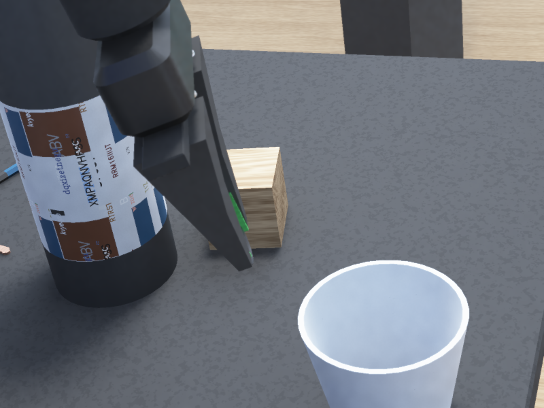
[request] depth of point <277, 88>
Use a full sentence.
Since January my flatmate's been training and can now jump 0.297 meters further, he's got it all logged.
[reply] The z-distance from the camera to point <277, 88> is 0.931 meters.
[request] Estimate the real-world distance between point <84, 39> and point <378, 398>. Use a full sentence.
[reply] The Euclidean distance from point <84, 39> to point <378, 398> measures 0.263 meters.
